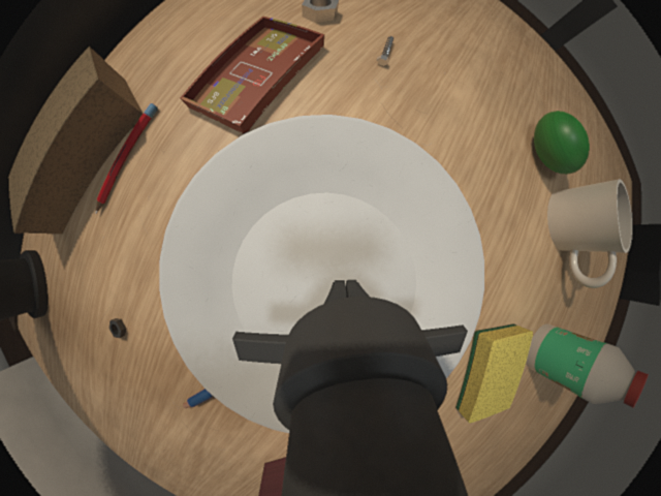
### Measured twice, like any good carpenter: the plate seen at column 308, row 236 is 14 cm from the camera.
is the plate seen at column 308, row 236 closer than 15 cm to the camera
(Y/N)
Y.

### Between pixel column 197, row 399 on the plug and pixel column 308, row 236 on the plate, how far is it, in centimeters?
15 cm.

